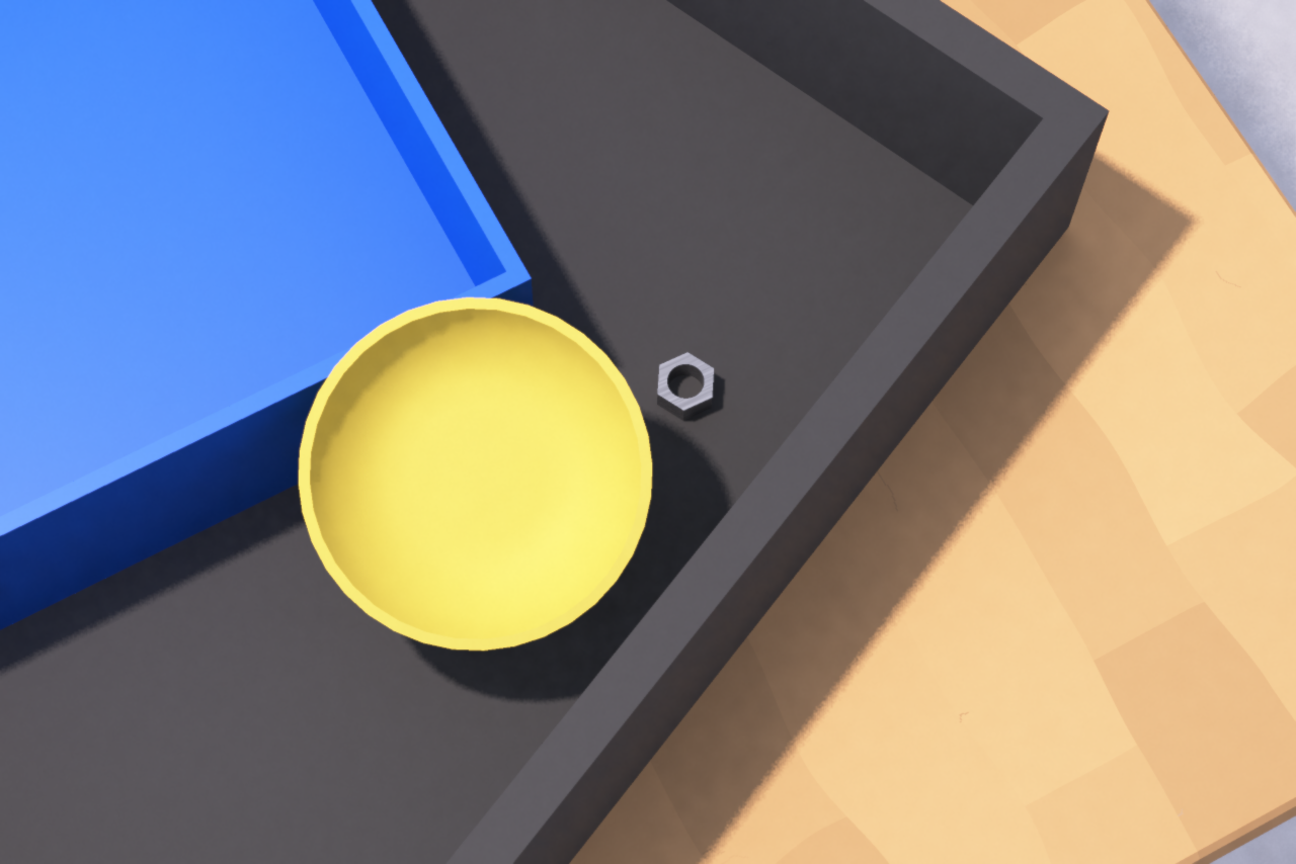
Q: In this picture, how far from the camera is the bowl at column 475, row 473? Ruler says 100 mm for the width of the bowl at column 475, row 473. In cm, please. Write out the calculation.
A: Physical size = 10.0 cm (given)
Endpoints: (350, 598), (599, 349)
Size in pixels = sqrt((599 - 350)**2 + (598 - 349)**2) = 352 px
Focal length ~ 2730 px
Depth = focal length * physical size / size in pixels = 2730 * 10.0 / 352 = 77.6 cm
